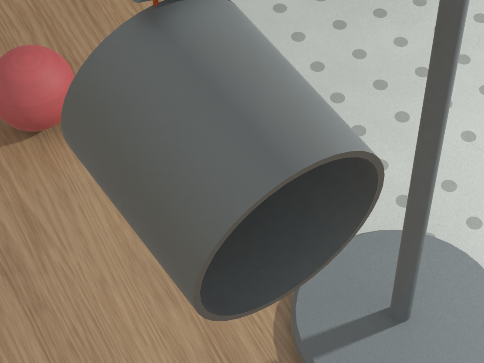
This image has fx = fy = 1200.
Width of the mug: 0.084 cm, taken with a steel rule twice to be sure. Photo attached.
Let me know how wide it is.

About 0.084 metres, going by the photo. Is 0.084 cm a typo?

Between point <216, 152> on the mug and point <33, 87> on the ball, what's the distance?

0.467 metres

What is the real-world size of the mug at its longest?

0.124 metres

